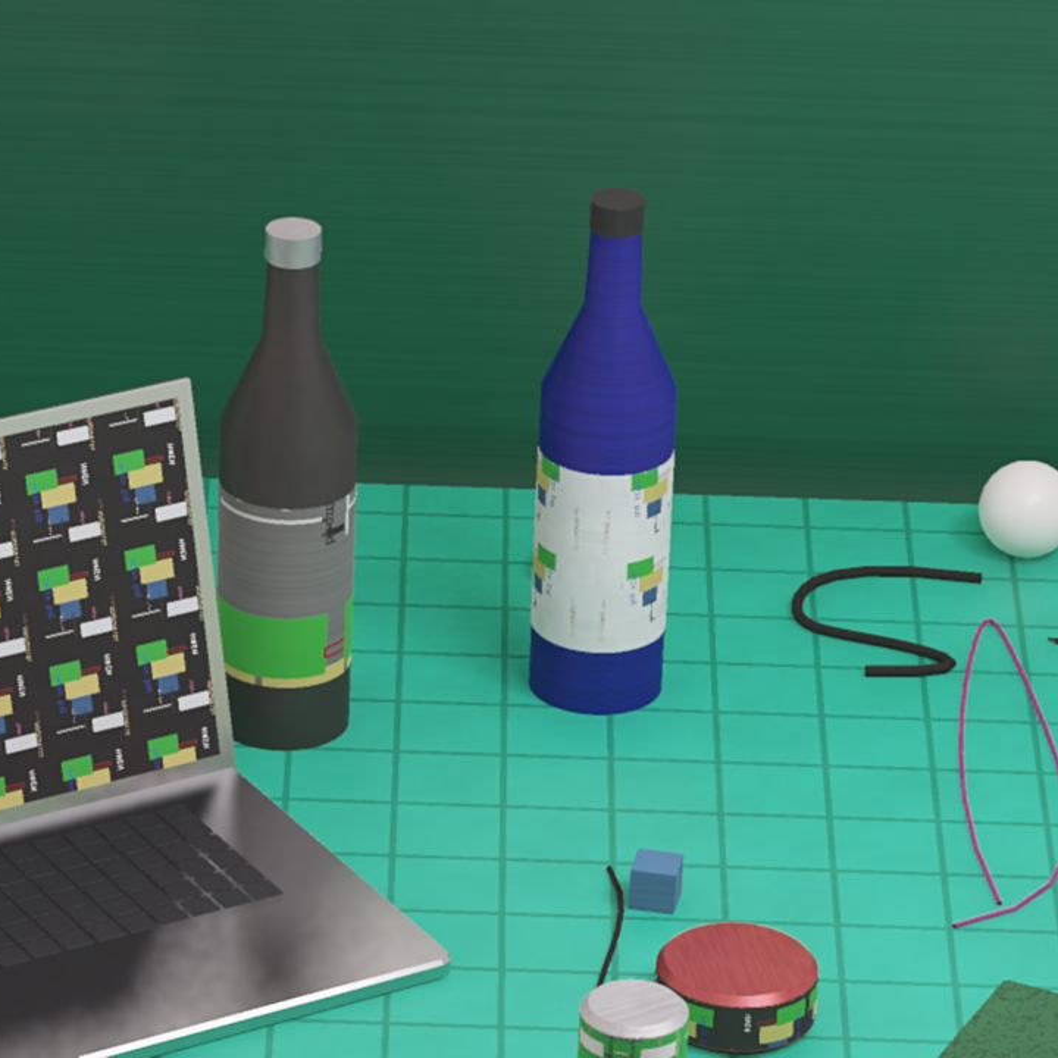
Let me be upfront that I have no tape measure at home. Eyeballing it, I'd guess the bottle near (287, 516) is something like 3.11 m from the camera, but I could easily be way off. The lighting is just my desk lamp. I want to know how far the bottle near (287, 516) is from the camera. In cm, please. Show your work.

Physical span ≈ 7.4 cm
Edge pixels: (219, 482), (354, 486)
Apparent span = √((354 − 219)² + (486 − 482)²) = 135 px
Focal length ≈ 7090 px
Distance = focal length × physical span / apparent span = 7090 × 7.4 / 135 = 388.6 cm
